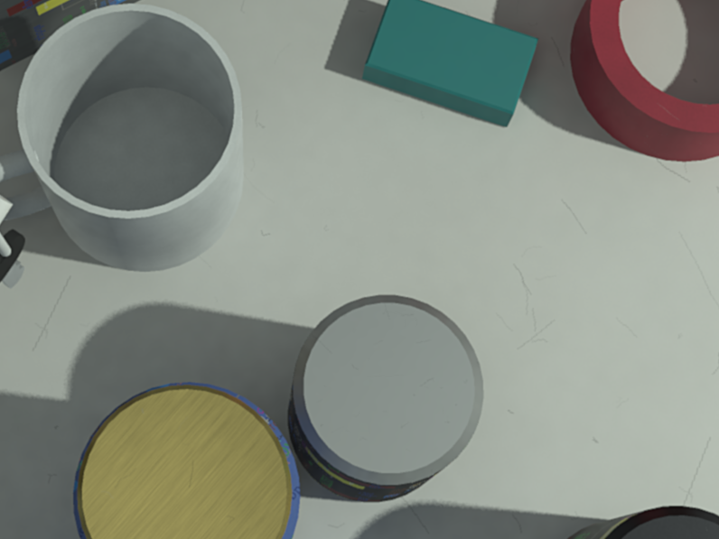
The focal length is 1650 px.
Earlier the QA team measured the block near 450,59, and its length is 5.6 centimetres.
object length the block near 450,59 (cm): 5.6
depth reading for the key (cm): 41.6
